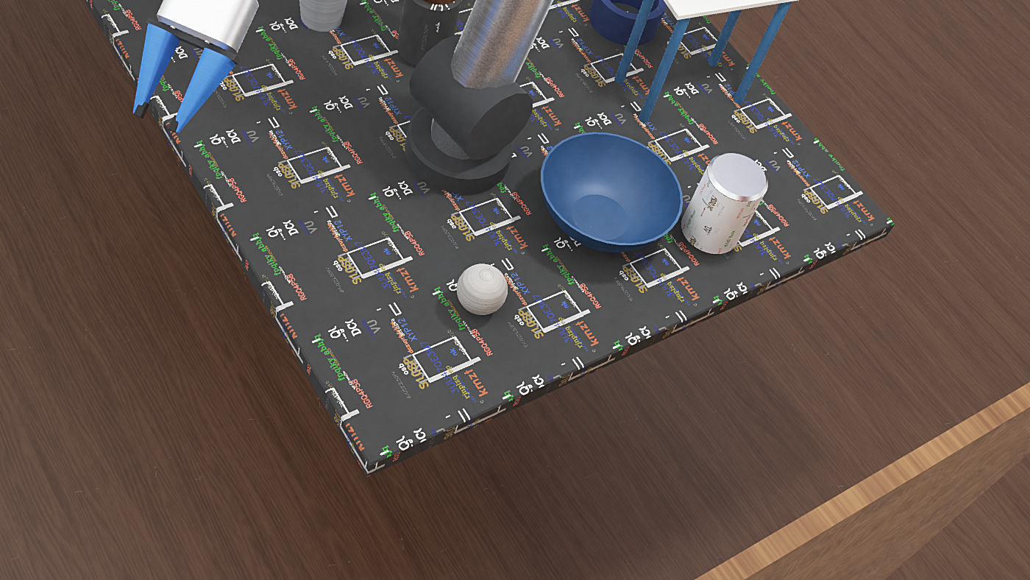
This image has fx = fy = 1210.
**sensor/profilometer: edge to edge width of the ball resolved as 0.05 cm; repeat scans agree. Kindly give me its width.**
Roughly 0.05 m. The 0.05 cm figure must have the wrong number or unit.

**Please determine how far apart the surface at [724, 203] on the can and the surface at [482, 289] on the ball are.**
roughly 0.31 m

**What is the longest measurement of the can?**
roughly 0.12 m

